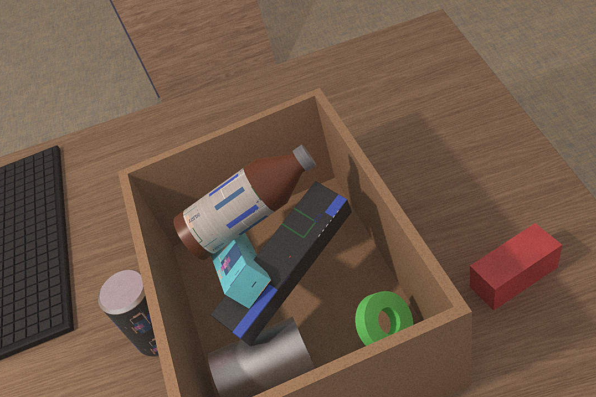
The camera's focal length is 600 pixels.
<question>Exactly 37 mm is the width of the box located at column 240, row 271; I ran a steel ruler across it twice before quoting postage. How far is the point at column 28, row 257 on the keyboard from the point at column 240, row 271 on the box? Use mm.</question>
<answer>377</answer>
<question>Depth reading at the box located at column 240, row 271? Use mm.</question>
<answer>498</answer>
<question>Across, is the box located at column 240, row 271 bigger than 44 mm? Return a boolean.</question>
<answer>false</answer>
